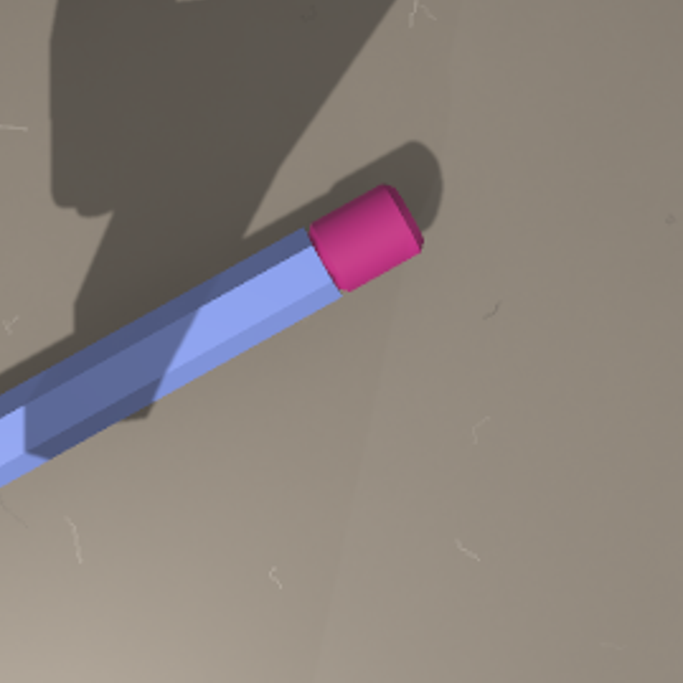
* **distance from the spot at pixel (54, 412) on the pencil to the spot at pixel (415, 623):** 4.9 centimetres
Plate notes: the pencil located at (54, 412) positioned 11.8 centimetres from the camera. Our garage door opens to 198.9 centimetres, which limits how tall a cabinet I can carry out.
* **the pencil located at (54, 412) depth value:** 11.8 centimetres
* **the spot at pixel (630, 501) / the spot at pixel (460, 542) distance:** 2.1 centimetres
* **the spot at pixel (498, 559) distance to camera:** 12.8 centimetres
